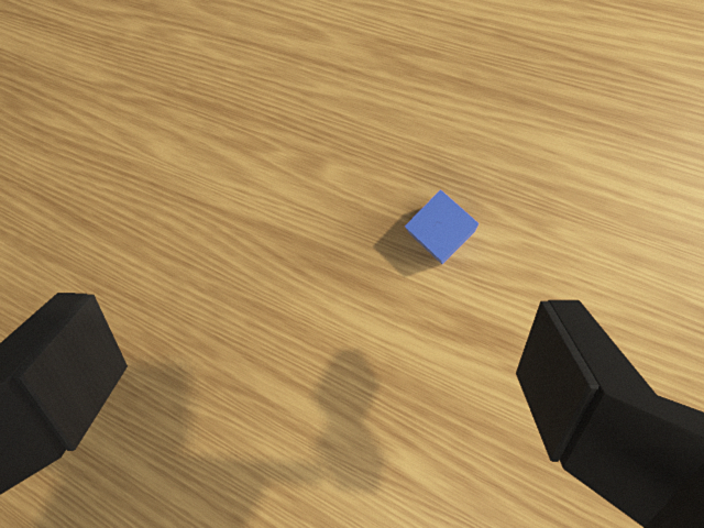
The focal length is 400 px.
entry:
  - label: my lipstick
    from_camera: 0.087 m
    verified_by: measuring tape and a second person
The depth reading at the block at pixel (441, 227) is 0.154 m.
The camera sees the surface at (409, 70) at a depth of 0.182 m.
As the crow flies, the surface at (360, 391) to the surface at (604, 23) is 0.185 m.
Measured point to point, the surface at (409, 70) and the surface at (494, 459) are 0.171 m apart.
